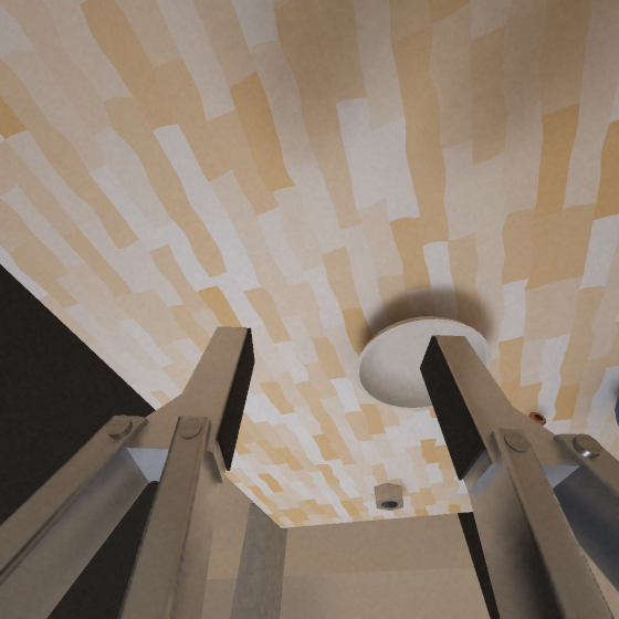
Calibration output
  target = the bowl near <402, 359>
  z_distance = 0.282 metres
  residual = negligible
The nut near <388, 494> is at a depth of 0.427 metres.
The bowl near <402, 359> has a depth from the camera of 0.282 metres.
